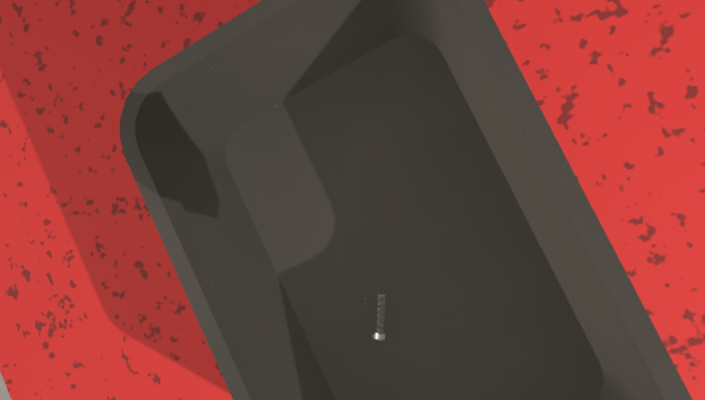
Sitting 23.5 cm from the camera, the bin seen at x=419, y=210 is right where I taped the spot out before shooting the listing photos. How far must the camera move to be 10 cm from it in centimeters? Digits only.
13.5
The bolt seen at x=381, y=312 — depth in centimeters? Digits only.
23.3
